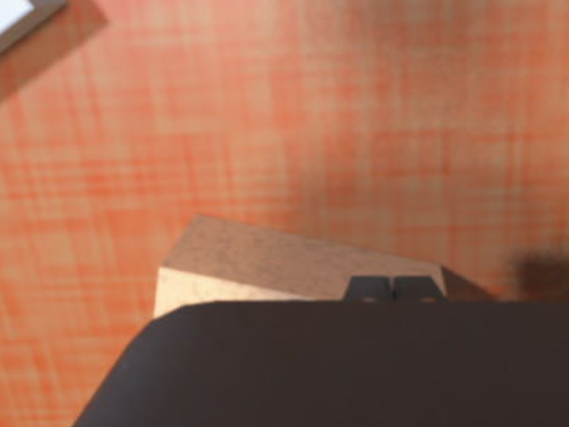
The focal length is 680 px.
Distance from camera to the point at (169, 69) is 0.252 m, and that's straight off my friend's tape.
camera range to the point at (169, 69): 0.252 m
